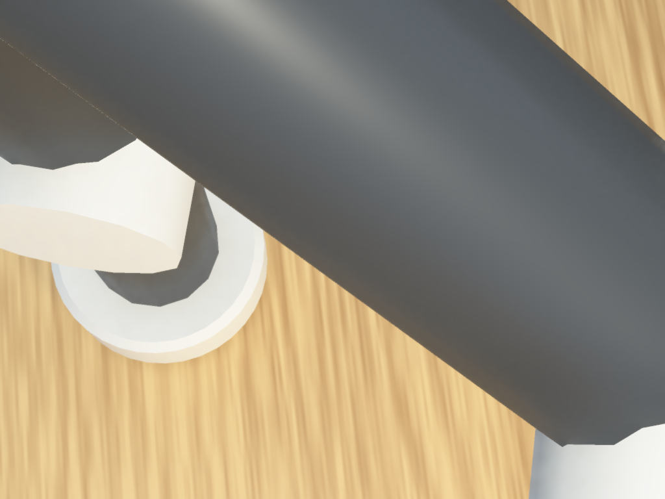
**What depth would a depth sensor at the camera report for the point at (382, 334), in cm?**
roughly 54.6 centimetres

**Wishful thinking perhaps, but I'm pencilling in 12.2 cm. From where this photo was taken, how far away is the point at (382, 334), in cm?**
roughly 54.6 centimetres

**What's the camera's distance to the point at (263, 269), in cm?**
roughly 53 centimetres

